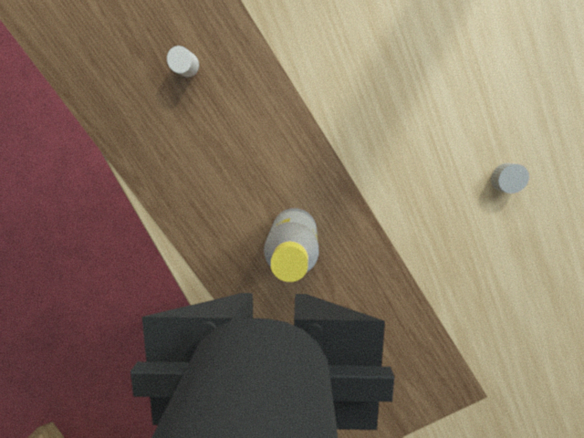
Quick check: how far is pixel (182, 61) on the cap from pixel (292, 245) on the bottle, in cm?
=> 20.3
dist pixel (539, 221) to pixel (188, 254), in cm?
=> 38.7
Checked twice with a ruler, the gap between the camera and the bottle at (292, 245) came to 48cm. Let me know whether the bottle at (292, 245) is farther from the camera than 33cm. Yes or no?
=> yes
